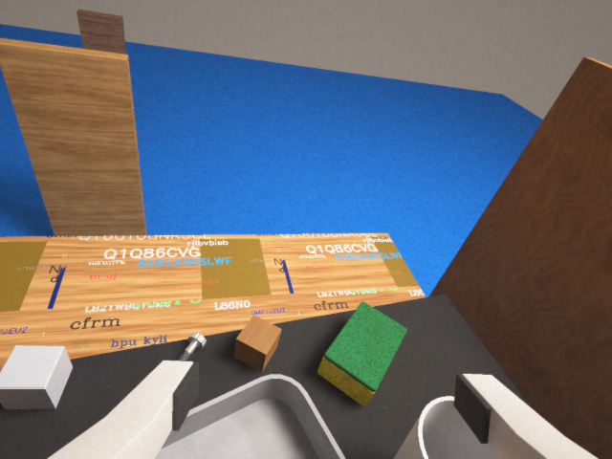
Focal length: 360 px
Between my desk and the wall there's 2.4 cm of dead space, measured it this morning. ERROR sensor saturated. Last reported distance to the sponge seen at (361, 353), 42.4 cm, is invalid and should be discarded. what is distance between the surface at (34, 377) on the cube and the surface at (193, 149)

235.3 cm.

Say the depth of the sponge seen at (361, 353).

39.2 cm.

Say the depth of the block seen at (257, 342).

38 cm.

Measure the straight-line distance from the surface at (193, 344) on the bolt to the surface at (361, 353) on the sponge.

18.1 cm.

